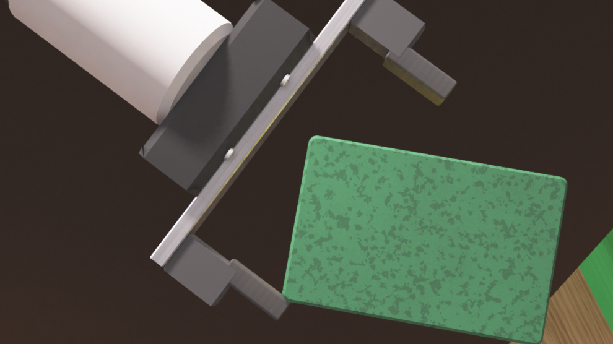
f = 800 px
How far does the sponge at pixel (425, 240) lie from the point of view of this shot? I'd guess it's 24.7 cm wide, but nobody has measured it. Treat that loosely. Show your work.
Actual size ≈ 5.9 cm
Edges: (411, 323), (439, 156)
Size in the image = √((439 - 411)² + (323 - 156)²) = 169 px
Distance = focal length · actual size / size in the image = 800 · 5.9 / 169 = 27.9 cm
